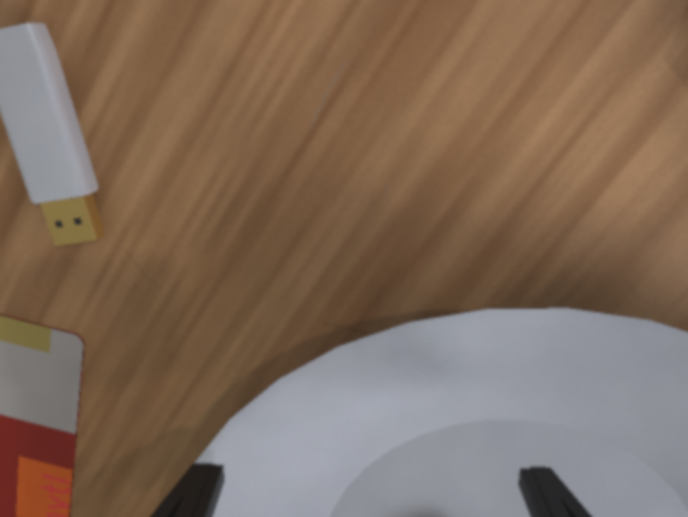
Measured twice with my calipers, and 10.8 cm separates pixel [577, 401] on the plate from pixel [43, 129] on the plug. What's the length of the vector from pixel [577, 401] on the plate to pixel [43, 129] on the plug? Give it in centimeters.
10.8cm.
